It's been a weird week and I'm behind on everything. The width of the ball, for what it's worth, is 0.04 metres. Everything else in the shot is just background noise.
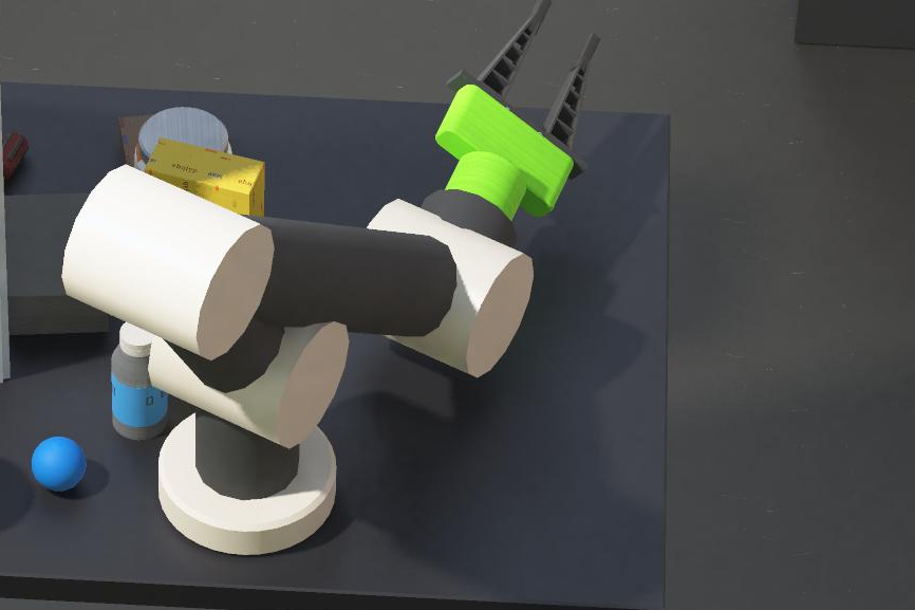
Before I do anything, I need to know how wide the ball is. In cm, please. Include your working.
Physical size = 4.0 cm (as stated)
So the width is 4.0 cm.
